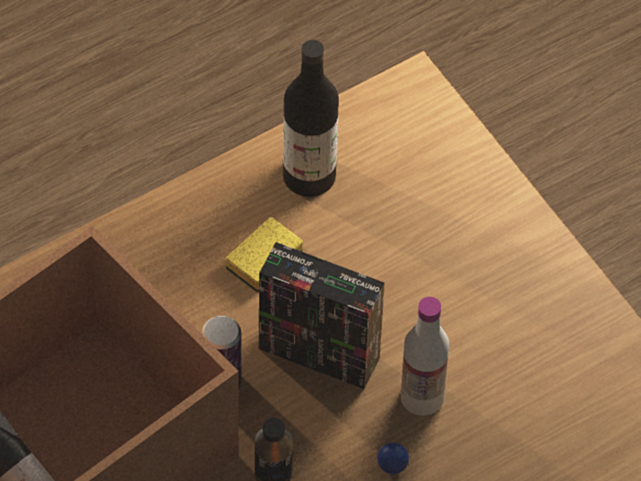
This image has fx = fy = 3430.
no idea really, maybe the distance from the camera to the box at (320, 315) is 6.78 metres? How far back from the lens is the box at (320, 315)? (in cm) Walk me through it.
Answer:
Physical size ≈ 17.6 cm
Endpoints: (259, 292), (380, 338)
Size in the image = √((380 - 259)² + (338 - 292)²) = 129 px
Depth = focal length × physical size / size in the image = 3430 × 17.6 / 129 = 468.0 cm
